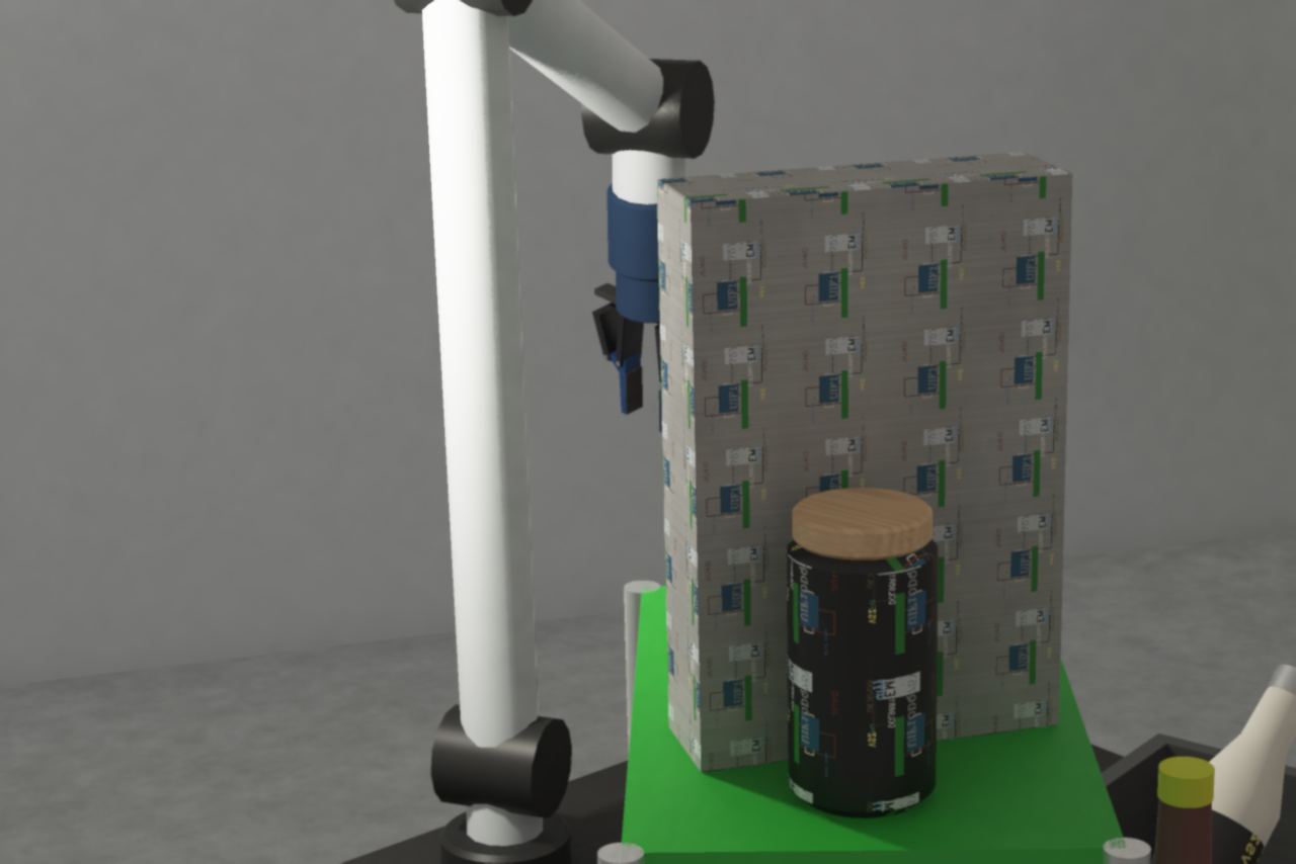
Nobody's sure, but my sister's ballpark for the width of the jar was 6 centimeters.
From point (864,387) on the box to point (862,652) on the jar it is 13 centimeters.
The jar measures 7 centimeters across.
